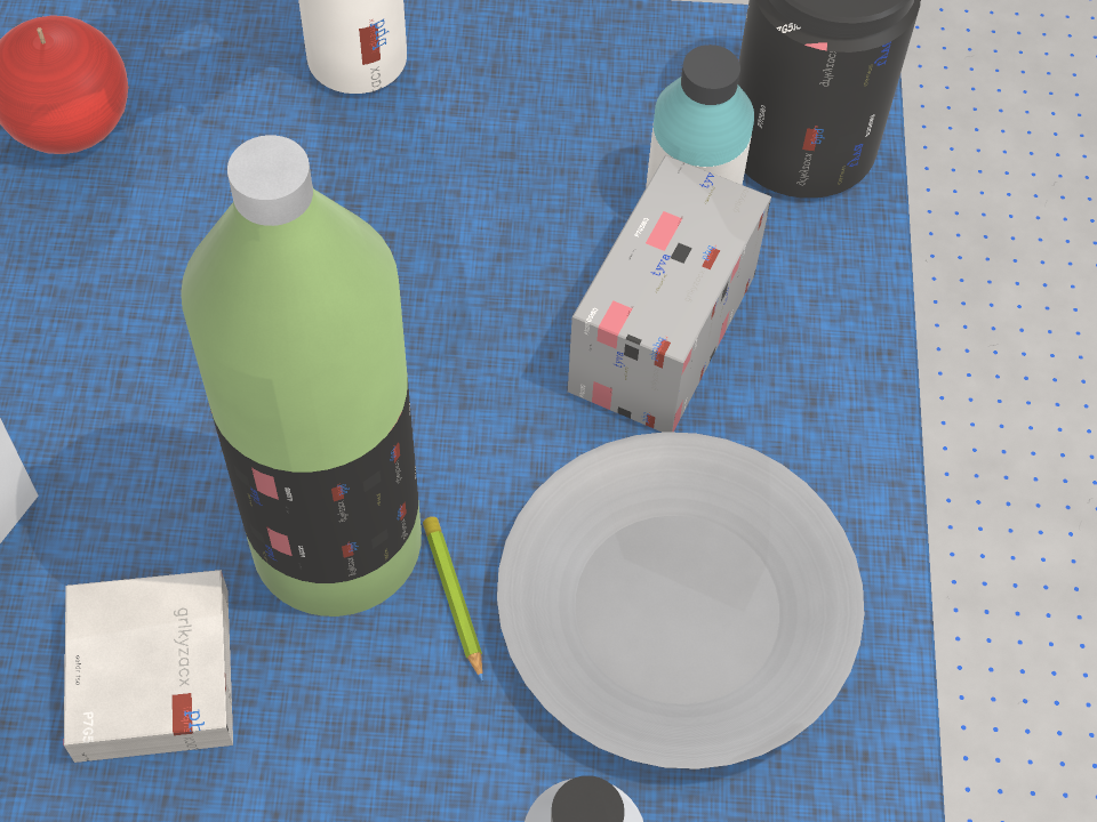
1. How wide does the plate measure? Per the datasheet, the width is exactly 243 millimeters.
Using the given value, 243 millimeters.
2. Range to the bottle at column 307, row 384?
Depth: 944 millimeters.
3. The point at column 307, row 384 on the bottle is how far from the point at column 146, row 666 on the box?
It comes to 300 millimeters.
